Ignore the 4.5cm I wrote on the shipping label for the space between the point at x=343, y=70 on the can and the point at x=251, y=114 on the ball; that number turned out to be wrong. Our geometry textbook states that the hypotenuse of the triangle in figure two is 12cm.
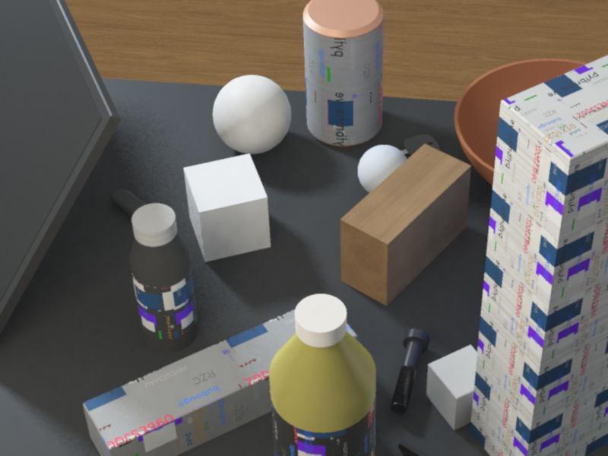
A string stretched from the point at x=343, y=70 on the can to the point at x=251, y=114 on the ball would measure 8.4cm.
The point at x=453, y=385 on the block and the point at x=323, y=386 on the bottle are 15.7cm apart.
